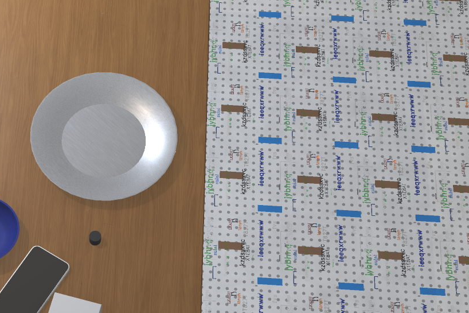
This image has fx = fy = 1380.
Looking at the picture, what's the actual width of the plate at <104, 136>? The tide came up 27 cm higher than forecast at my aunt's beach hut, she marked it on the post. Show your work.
Depth ≈ 235.8 cm
Edges: (30, 136), (176, 136)
Apparent size = 176 - 30 = 146 px
Actual size = depth · apparent size / focal length = 235.8 · 146 / 1380 = 24.9 cm
